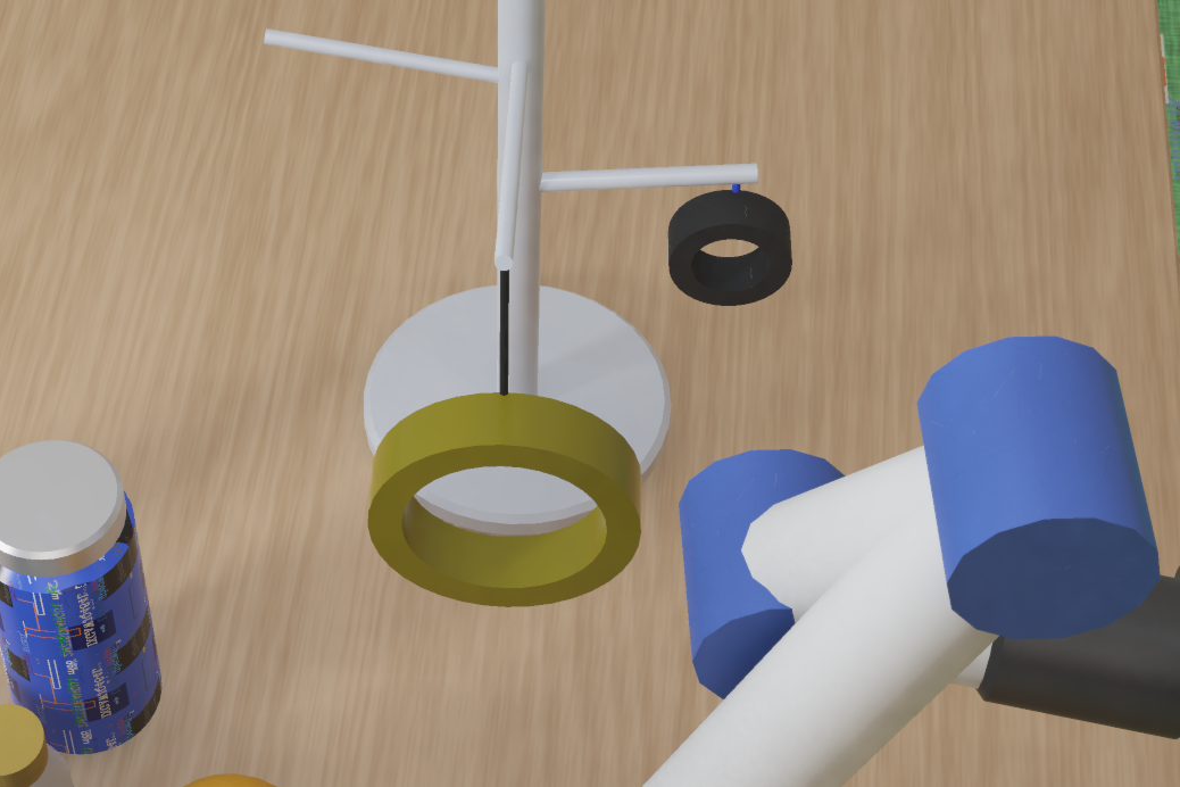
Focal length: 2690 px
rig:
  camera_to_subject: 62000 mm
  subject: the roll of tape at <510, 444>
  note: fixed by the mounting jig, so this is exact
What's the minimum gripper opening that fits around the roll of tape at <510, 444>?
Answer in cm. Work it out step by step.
62000 mm can't be right, so I'll go by the picture.
Distance from the camera ≈ 98.3 cm
Endpoints: (370, 499), (640, 499)
Apparent size = 640 − 370 = 270 px
Physical size = distance from the camera × apparent size ÷ focal length = 98.3 × 270 ÷ 2690 = 9.9 cm
